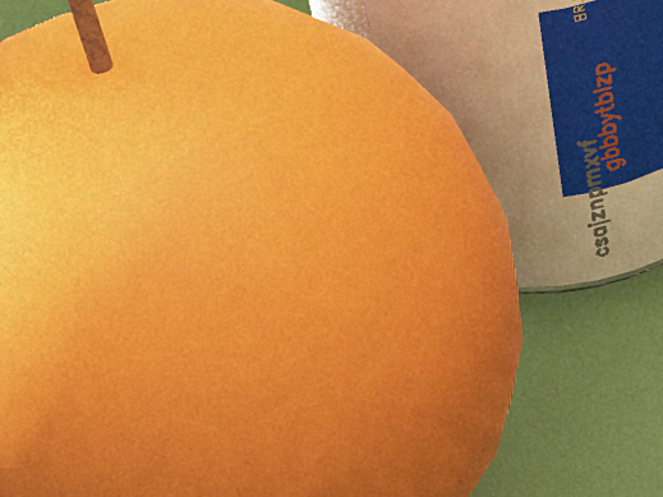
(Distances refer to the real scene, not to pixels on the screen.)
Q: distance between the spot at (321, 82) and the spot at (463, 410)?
3.9 cm
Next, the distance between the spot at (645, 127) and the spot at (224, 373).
9.1 cm
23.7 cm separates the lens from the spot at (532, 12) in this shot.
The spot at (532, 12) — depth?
23.7 cm
